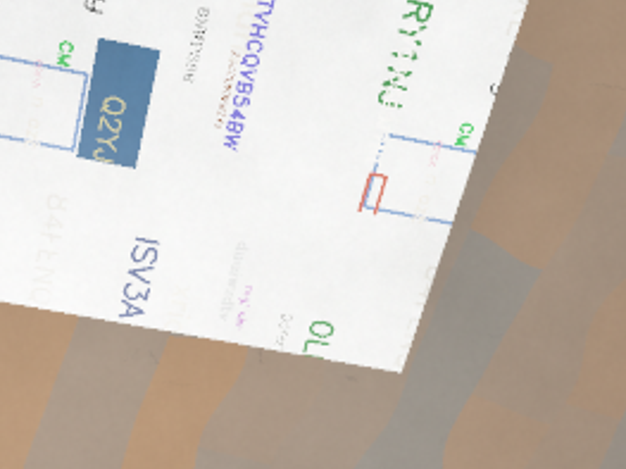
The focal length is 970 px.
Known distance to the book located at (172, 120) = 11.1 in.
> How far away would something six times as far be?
That comes to 66.6 in.
